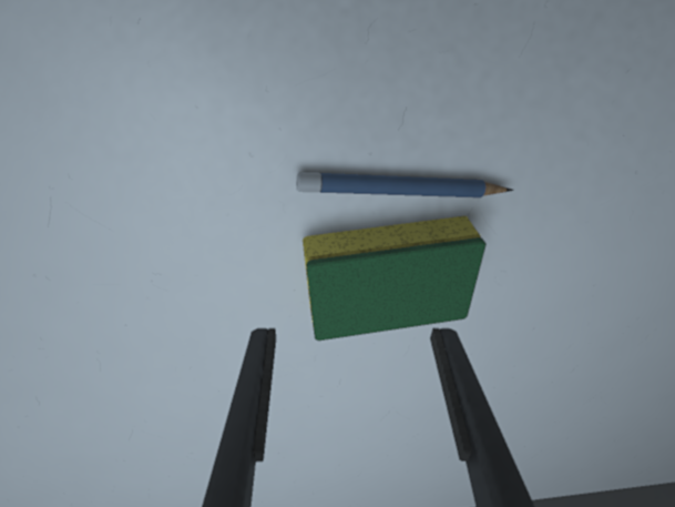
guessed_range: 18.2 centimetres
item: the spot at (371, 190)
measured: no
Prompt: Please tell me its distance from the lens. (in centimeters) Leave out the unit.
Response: 22.6

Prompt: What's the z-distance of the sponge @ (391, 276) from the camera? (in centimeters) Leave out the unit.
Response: 24.6

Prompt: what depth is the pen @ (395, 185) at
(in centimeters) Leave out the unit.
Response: 22.8

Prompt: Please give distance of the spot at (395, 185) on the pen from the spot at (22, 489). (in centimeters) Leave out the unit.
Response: 47.3

